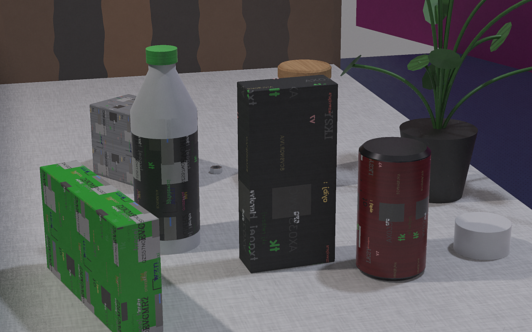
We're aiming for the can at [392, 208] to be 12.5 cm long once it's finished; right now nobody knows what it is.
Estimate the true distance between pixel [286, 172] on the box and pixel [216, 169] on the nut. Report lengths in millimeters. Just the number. 302
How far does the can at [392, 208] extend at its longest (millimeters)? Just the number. 133
